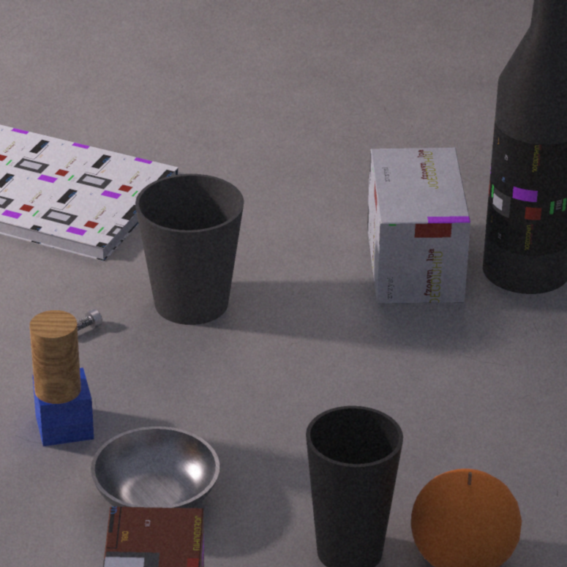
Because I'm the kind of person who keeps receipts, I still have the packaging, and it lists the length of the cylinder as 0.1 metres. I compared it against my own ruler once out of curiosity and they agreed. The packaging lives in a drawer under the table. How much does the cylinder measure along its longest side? 0.1 metres
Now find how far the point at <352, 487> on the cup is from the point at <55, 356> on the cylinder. 0.37 metres
